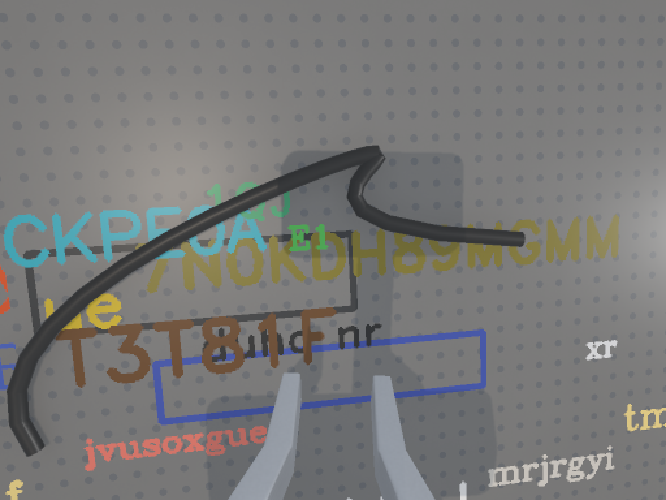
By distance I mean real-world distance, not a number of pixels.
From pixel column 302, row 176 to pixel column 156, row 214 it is 0.06 m.
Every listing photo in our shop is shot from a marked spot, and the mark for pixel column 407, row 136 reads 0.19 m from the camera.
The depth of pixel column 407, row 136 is 0.19 m.
